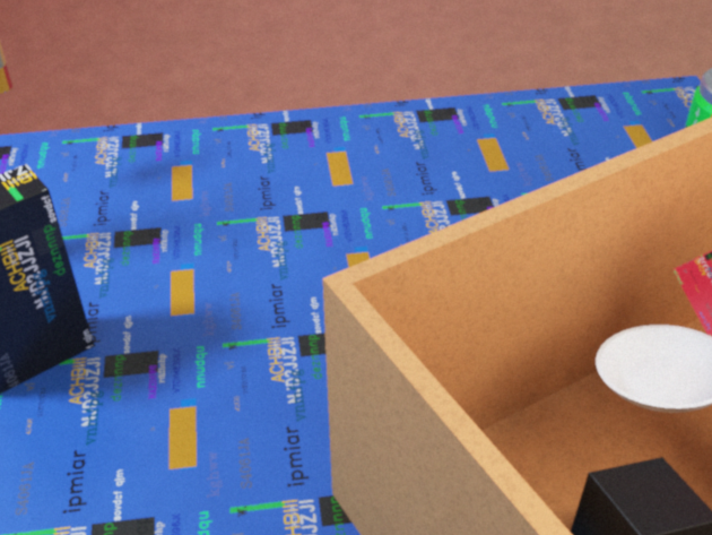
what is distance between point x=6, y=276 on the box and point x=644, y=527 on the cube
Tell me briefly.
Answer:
My estimate is 48.7 centimetres.
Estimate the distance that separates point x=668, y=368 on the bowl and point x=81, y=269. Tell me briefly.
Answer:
Looks like 53.7 centimetres.
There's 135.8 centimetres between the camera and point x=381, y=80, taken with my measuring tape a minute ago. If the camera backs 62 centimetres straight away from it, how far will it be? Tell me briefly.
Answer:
That would be 197.8 centimetres.
